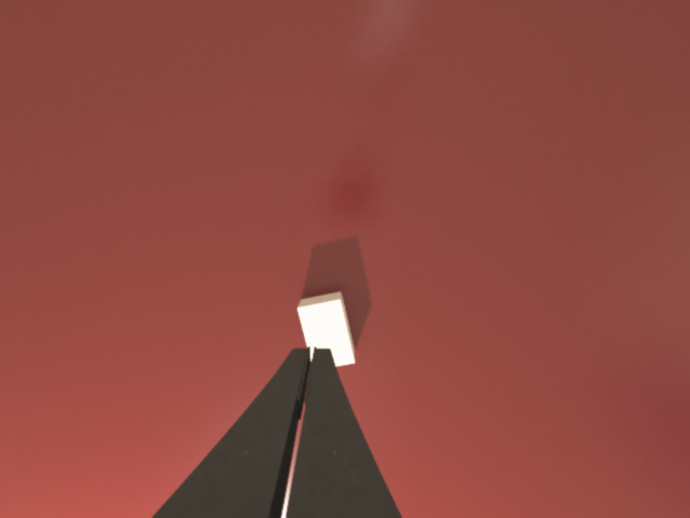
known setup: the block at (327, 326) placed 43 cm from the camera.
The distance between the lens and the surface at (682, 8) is 37.5 cm.
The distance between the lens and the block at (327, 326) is 43 cm.
